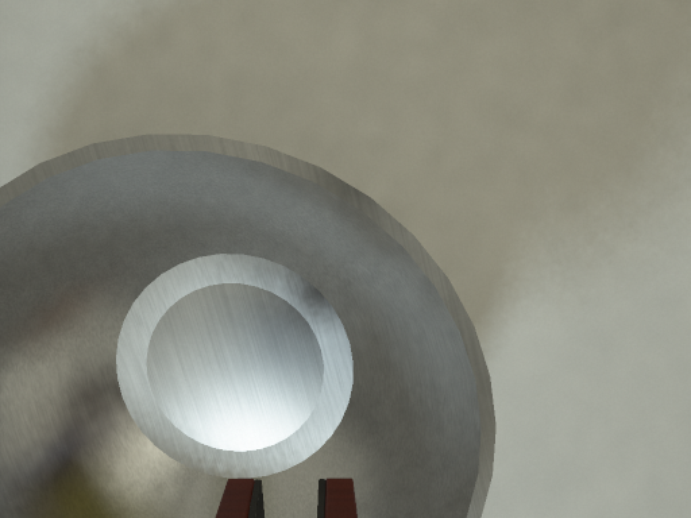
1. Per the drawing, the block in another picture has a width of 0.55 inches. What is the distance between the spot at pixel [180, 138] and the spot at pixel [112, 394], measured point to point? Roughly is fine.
3 inches
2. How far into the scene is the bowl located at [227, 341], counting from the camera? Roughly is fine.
6 inches
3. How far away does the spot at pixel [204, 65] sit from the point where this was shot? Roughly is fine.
5 inches
